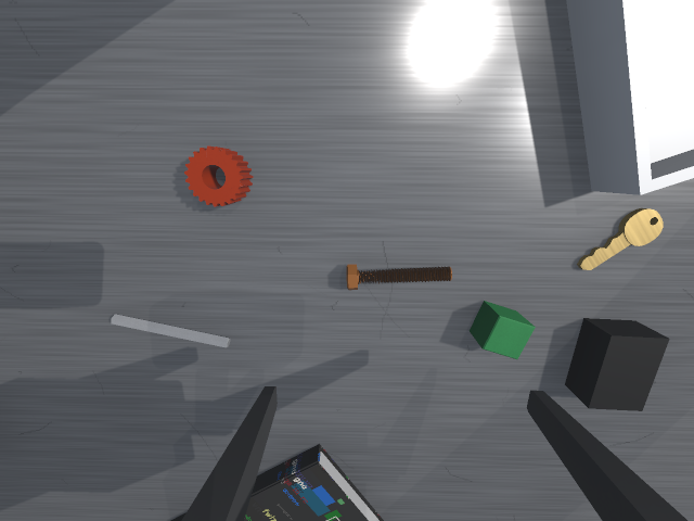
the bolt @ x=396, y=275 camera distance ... 16 cm
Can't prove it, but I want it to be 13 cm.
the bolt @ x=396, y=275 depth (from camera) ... 16 cm
